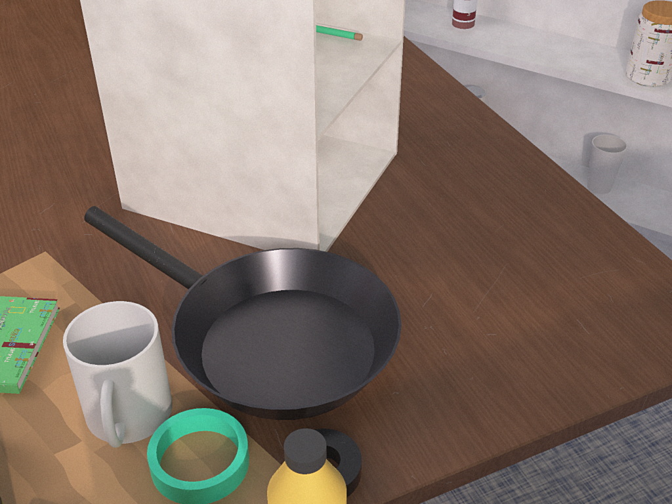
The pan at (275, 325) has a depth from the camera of 938 mm.
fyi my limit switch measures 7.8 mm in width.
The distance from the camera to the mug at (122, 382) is 767 mm.
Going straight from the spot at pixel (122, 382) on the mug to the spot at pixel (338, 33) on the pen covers 557 mm.
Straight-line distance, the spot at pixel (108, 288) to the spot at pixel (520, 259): 495 mm.
